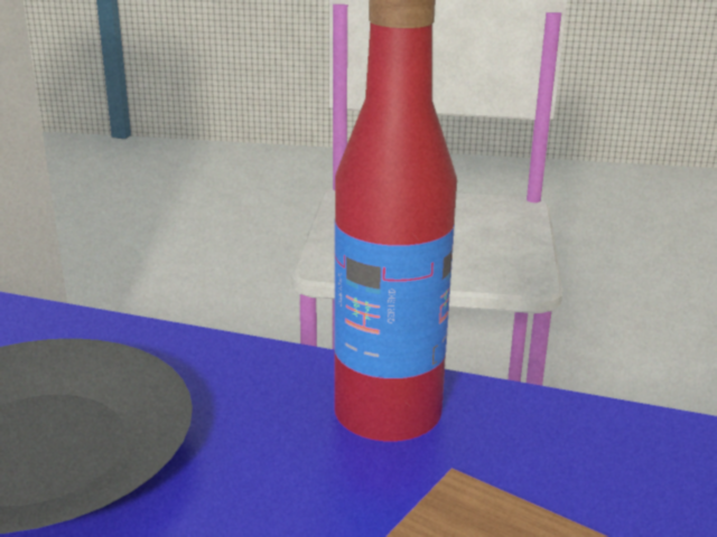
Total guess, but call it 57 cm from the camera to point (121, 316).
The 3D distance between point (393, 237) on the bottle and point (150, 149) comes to 305.6 cm.
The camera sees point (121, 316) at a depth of 60.9 cm.
